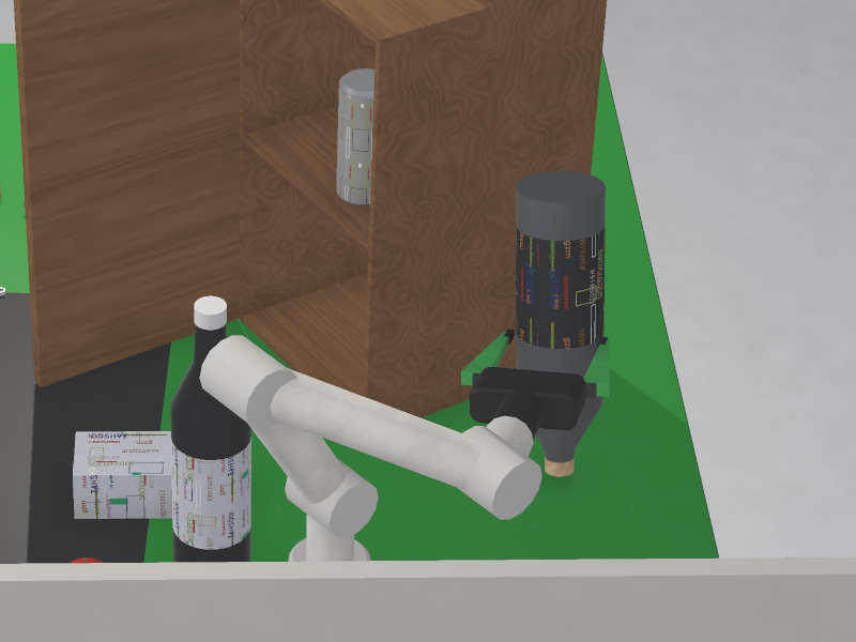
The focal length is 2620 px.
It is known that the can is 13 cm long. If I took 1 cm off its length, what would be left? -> 12 cm
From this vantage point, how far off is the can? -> 245 cm
